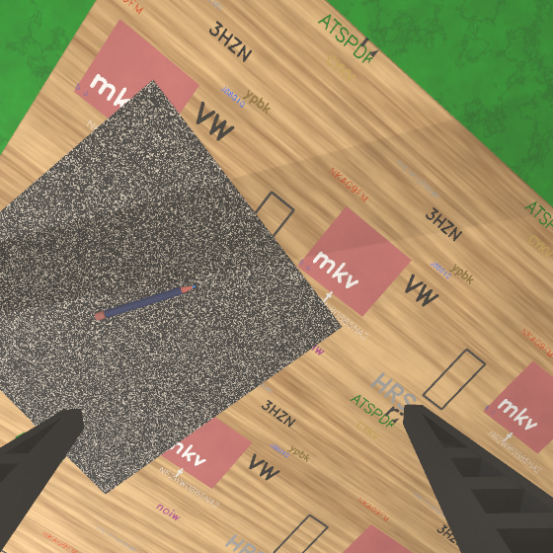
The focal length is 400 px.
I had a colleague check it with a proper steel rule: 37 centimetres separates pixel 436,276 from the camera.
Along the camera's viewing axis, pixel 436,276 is 37 centimetres out.
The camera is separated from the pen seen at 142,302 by 36.5 centimetres.
